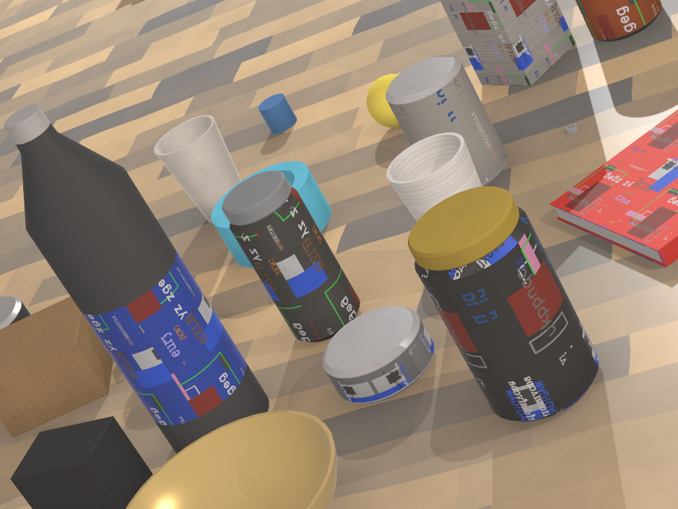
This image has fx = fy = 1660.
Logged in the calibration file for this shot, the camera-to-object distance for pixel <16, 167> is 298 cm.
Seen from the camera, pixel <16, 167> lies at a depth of 298 cm.
